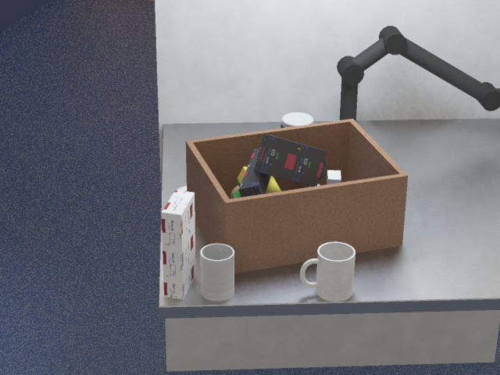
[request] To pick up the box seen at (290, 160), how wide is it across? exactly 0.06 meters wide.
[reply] 0.06 meters
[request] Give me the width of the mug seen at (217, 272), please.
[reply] 0.05 meters wide.
